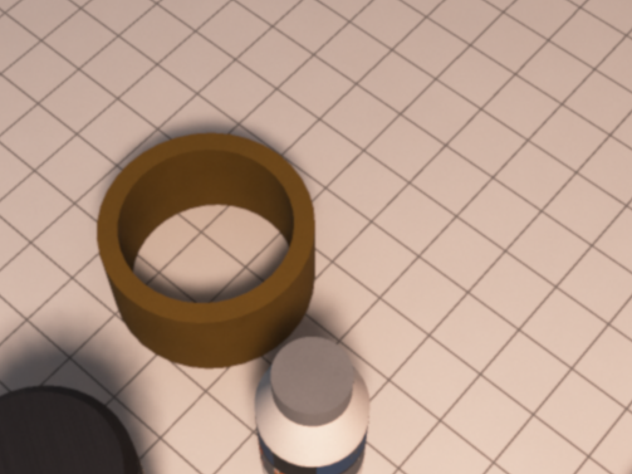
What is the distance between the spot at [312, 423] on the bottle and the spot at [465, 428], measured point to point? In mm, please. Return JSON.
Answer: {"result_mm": 109}
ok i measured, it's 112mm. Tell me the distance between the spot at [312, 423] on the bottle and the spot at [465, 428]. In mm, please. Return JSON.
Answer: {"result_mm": 112}
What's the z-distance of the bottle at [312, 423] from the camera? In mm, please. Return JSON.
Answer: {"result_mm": 433}
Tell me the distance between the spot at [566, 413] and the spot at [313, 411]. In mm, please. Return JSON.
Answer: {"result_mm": 151}
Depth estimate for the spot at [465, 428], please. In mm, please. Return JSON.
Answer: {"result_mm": 521}
